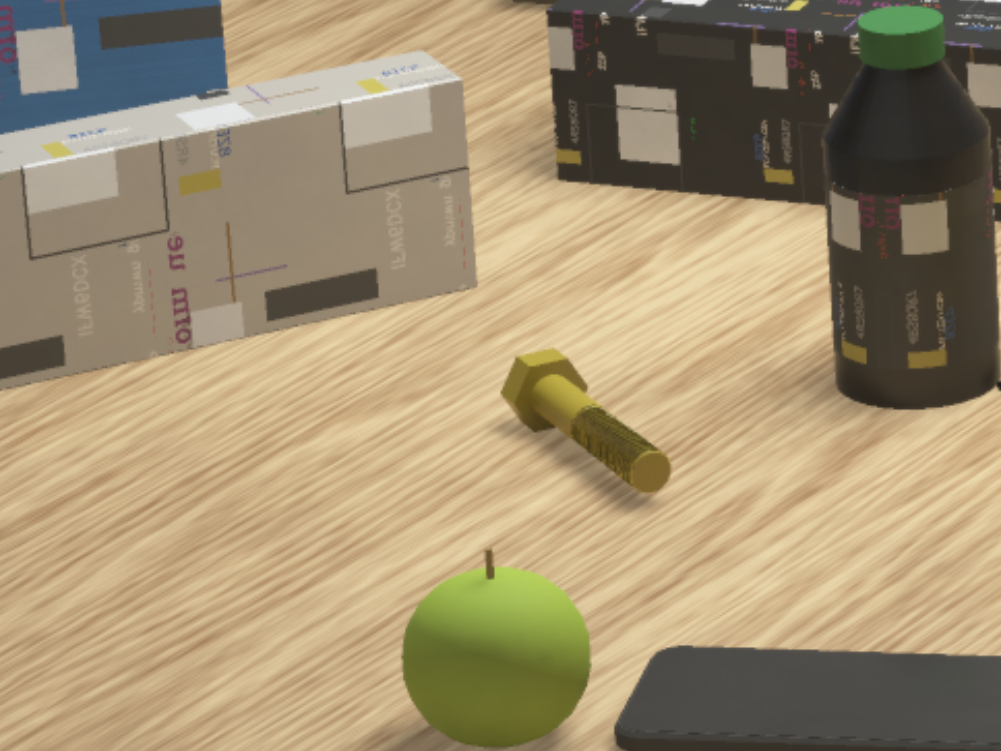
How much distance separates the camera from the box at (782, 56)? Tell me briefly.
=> Estimated at 2.82 m.
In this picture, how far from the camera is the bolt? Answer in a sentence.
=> The camera is 2.6 m from the bolt.
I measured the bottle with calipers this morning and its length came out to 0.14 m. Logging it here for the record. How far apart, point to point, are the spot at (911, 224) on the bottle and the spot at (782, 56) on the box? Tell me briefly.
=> 0.21 m
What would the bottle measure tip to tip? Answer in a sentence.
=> It's 0.14 m.
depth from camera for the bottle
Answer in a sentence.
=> It's 2.56 m away.
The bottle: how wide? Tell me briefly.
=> 0.06 m wide.
